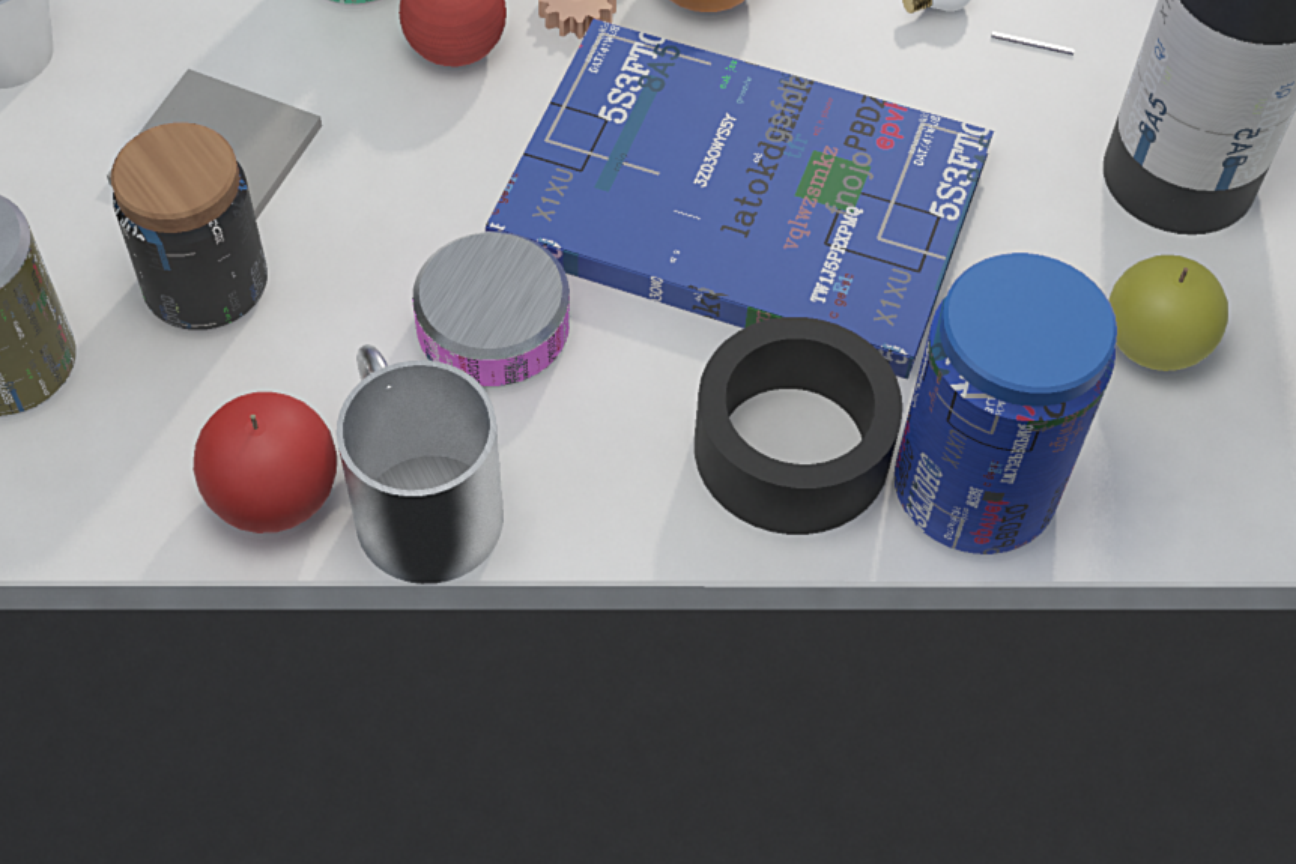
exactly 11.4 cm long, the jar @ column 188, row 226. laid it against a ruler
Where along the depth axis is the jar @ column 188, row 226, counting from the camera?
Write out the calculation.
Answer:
Physical span ≈ 11.4 cm (from the question)
Opposite edges: (157, 127), (223, 325)
Span in the image = √((223 − 157)² + (325 − 127)²) = 209 px
Focal length ≈ 1910 px
Distance from the camera = focal length × physical span ÷ span in the image = 1910 × 11.4 ÷ 209 = 104.2 cm
